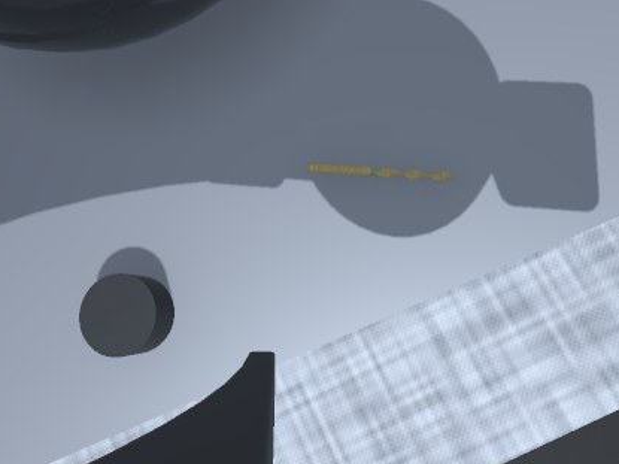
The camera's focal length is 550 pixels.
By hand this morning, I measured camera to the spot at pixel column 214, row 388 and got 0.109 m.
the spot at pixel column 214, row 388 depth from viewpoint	0.109 m.
